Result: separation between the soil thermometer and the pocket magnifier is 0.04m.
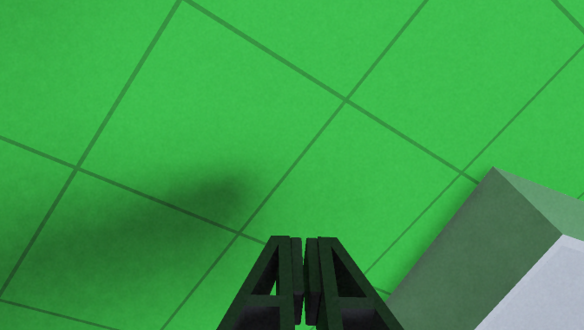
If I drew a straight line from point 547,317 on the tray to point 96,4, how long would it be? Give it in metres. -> approximately 0.212m
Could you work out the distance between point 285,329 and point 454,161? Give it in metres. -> approximately 0.096m
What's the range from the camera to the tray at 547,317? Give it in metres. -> approximately 0.23m
